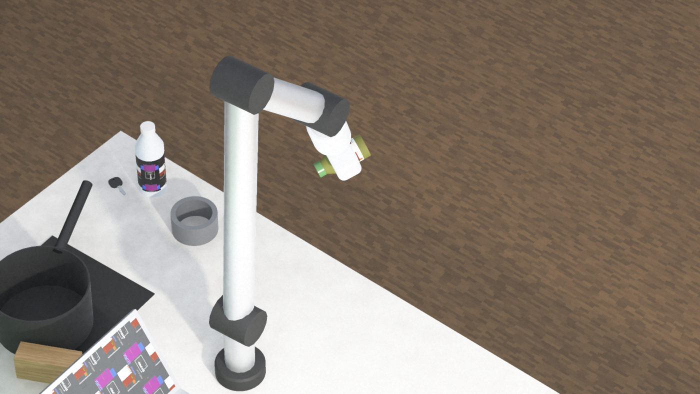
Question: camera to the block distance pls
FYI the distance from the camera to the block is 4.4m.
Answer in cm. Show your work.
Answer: Depth = 440.0 cm, as given
There's nothing to calculate: the depth is 440.0 cm.
